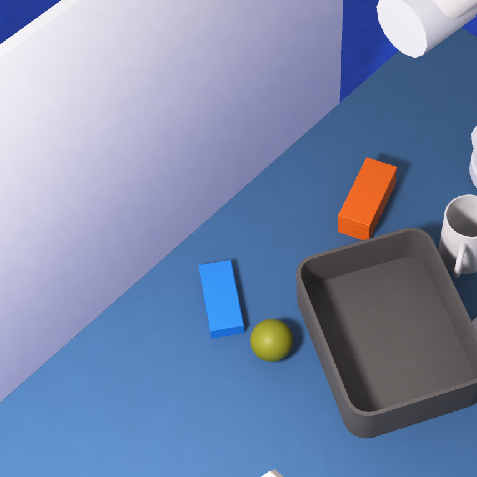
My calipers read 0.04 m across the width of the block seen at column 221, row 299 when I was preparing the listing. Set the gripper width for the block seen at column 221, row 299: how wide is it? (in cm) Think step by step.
Real size = 4.0 cm (your figure)
Answer: 4.0 cm
